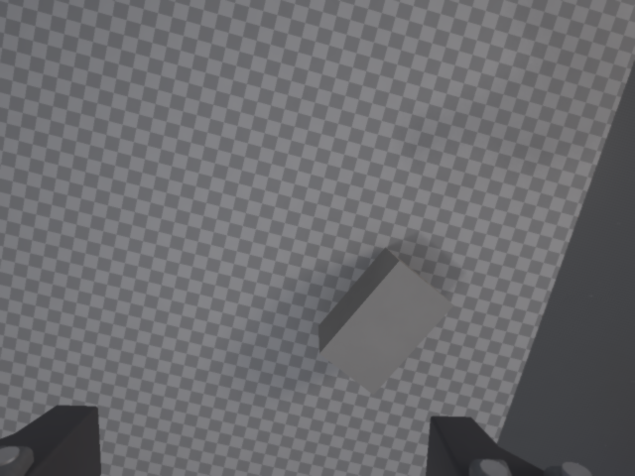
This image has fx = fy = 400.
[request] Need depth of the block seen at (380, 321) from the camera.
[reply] ~34.1 cm
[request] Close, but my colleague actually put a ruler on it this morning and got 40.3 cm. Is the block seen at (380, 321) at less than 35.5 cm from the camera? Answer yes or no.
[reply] no
